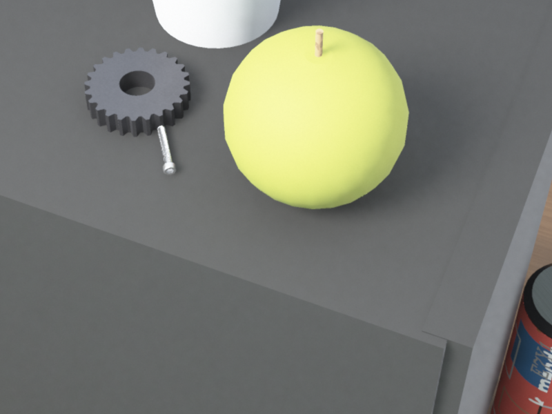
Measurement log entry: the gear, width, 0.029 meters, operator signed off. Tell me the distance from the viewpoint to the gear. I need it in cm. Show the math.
Actual size ≈ 2.9 cm (from the question)
Edges: (85, 95), (189, 88)
Apparent size = √((189 − 85)² + (95 − 88)²) = 104 px
Focal length ≈ 1190 px
Depth = focal length × actual size / apparent size = 1190 × 2.9 / 104 = 33.2 cm
